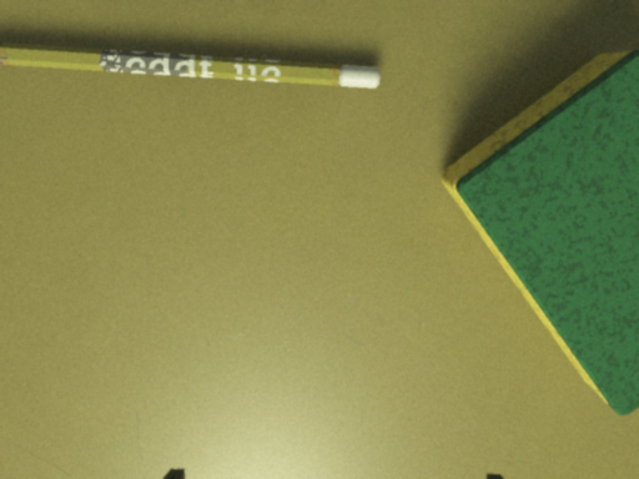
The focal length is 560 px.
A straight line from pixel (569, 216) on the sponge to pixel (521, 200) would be 0.018 m long.
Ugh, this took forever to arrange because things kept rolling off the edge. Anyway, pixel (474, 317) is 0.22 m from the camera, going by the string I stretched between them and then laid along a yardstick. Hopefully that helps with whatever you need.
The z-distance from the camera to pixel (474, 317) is 0.22 m.
